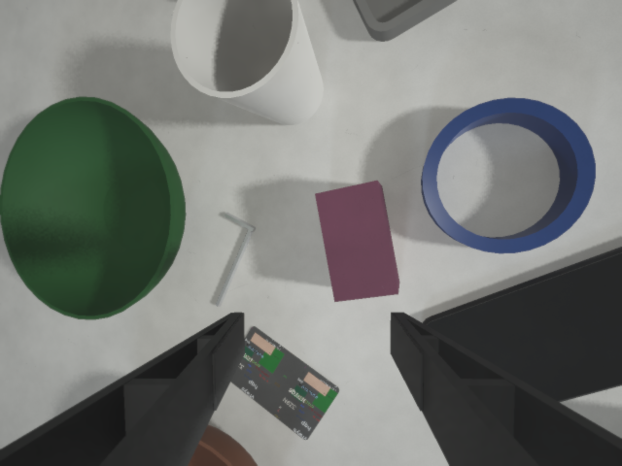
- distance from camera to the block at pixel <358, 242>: 21.3 centimetres
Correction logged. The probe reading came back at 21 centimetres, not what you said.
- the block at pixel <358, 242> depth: 21 centimetres
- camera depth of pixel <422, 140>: 23.6 centimetres
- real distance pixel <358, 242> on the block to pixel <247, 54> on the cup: 14.8 centimetres
